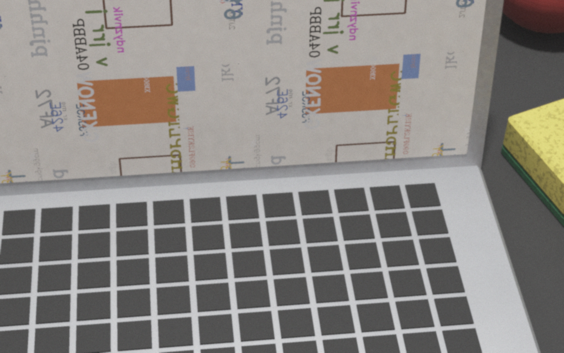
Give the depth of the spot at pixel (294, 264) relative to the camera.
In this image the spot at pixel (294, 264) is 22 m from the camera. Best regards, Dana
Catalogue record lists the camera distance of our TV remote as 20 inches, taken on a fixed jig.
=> I think there's been a mix-up: it looks like 21.9 inches, not 22 m.
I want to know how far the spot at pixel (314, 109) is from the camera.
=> ~22.6 inches
